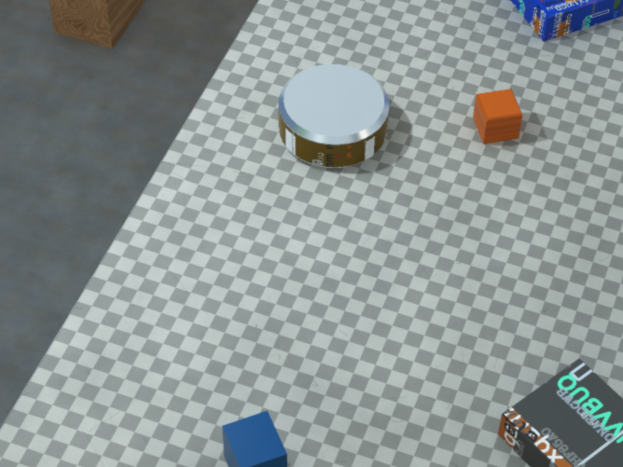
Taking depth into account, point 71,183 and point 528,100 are 103.5 centimetres apart.
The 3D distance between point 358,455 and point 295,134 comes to 26.8 centimetres.
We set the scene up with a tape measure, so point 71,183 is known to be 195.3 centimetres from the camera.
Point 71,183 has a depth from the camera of 195.3 centimetres.
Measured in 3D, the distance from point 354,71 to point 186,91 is 98.5 centimetres.
